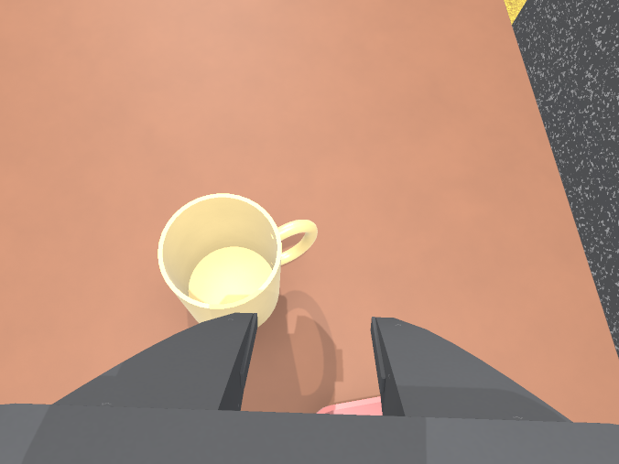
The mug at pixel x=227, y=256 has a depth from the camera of 43 cm.
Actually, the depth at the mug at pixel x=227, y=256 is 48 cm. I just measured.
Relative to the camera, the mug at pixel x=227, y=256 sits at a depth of 48 cm.
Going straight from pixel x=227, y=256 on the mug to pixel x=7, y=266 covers 21.3 cm.
